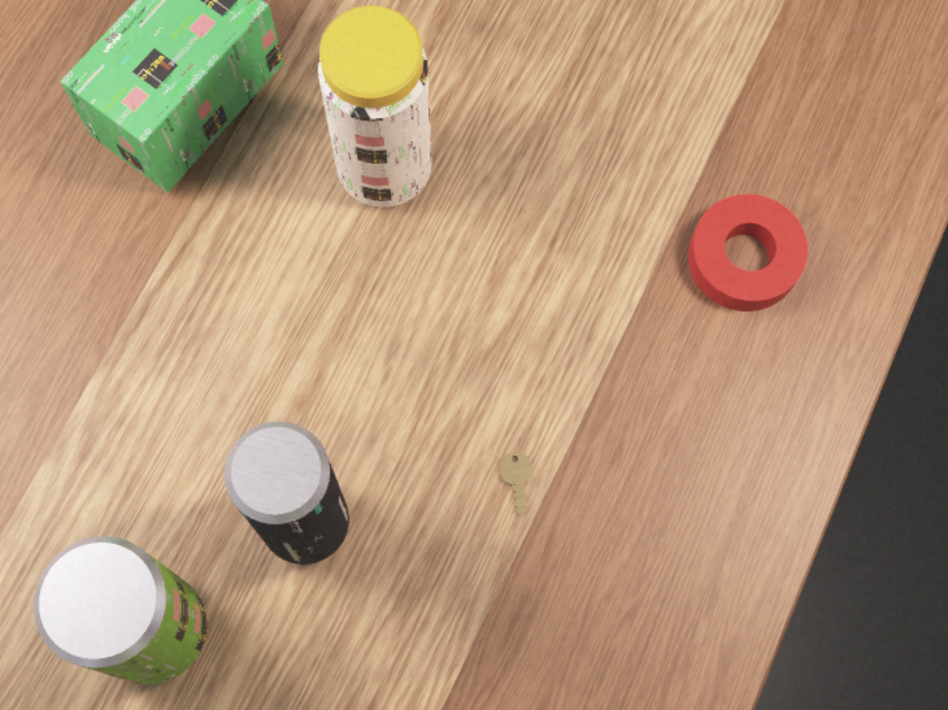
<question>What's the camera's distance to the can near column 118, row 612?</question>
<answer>0.661m</answer>
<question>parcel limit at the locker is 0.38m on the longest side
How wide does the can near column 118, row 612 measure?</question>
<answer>0.063m</answer>
